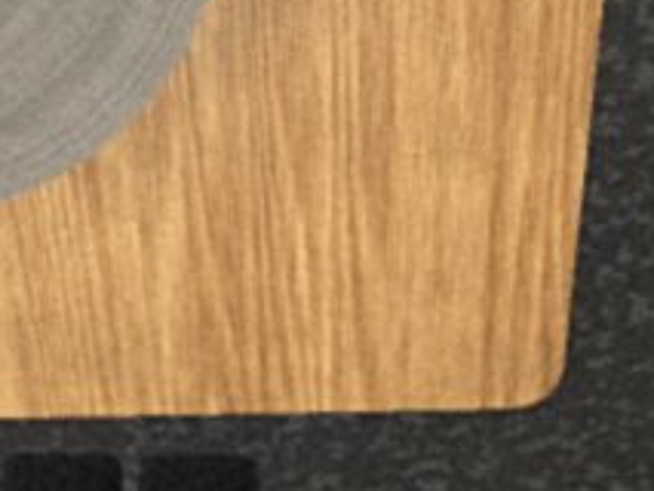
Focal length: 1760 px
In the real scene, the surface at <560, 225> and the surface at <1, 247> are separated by 130mm, point to point.
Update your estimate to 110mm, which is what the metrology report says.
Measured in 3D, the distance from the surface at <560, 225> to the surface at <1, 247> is 110mm.
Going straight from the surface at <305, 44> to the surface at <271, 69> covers 8mm.
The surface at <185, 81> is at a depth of 321mm.
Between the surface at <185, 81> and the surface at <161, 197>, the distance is 30mm.
